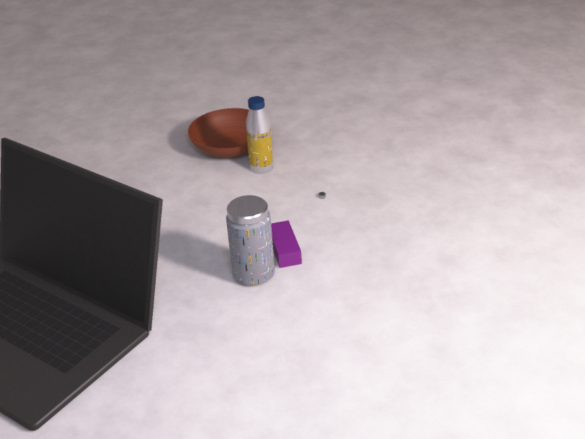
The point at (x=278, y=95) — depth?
1.99 m
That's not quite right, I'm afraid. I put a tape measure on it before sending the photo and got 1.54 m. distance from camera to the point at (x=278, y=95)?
1.54 m
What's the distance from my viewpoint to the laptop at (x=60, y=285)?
1.13 m
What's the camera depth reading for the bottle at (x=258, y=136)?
1.3 m
